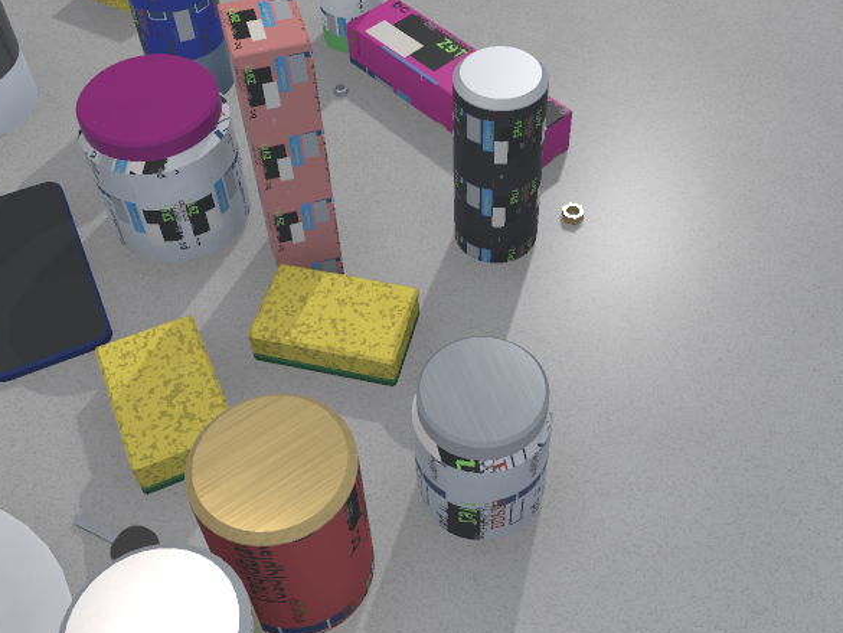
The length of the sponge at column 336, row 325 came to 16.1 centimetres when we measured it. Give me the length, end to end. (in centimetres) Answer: 16.1 centimetres
